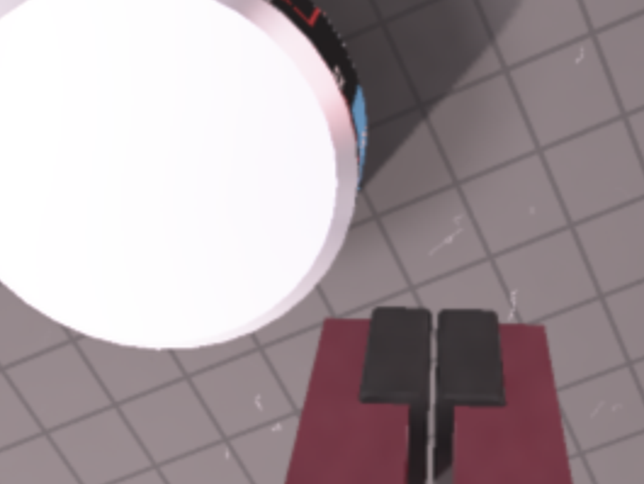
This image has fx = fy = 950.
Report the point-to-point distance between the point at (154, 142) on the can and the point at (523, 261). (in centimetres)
9.5cm
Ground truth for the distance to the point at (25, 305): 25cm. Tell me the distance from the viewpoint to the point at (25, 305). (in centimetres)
25cm
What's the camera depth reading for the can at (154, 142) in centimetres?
19cm
